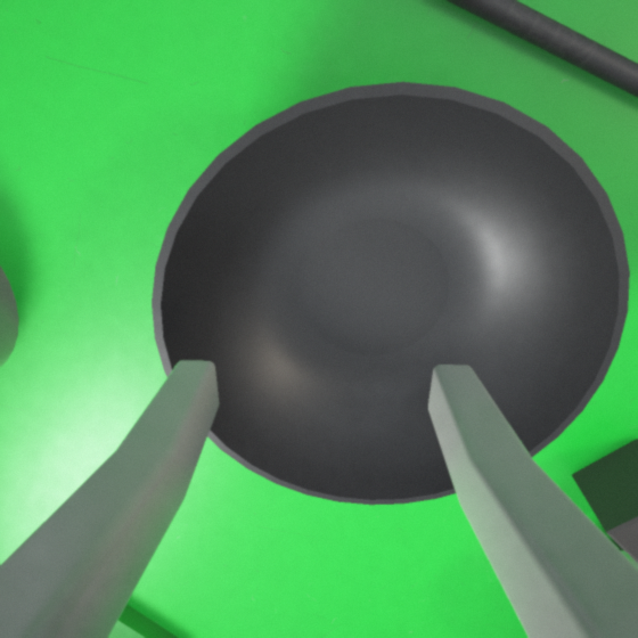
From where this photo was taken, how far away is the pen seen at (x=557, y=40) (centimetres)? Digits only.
14.2
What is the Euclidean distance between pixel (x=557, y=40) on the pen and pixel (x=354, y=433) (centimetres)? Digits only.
16.3
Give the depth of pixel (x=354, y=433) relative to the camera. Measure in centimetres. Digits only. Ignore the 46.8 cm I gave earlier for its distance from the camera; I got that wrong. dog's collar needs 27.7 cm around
20.1
